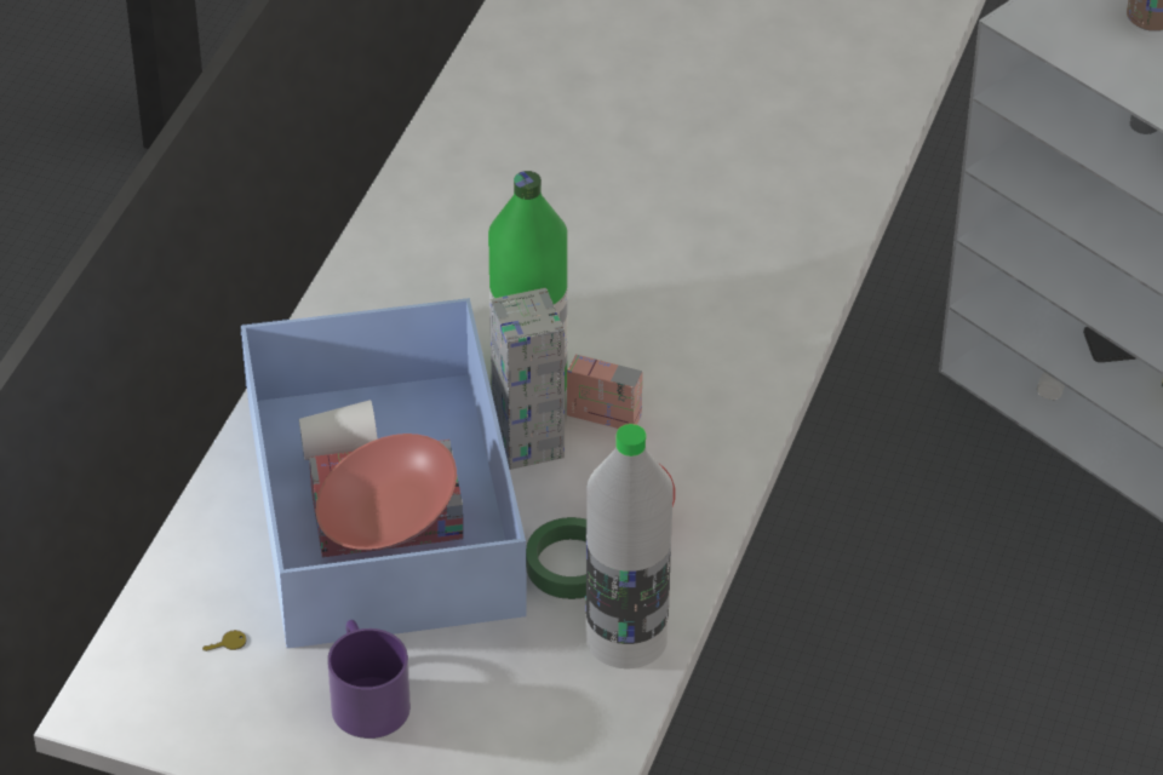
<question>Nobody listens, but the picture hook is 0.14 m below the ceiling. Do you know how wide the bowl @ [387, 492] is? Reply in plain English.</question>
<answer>Just about 0.16 m.</answer>
